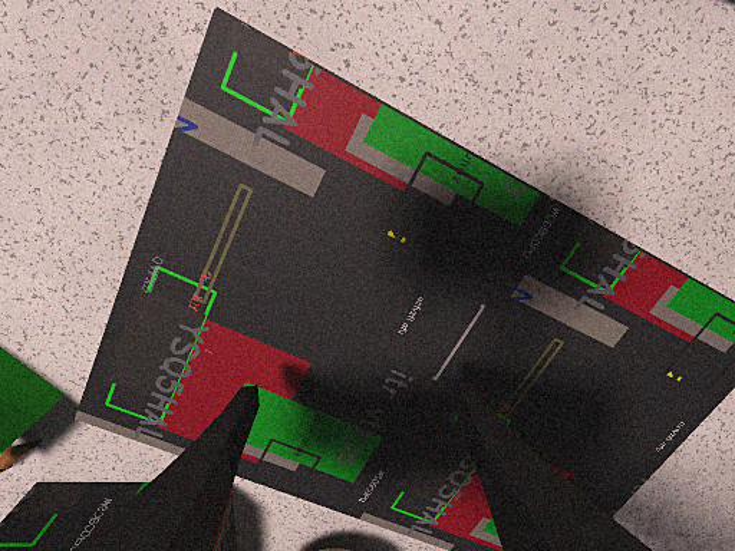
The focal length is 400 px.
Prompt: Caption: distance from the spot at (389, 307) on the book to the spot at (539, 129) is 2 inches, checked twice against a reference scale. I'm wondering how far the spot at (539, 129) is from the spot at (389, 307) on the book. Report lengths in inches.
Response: 2 inches

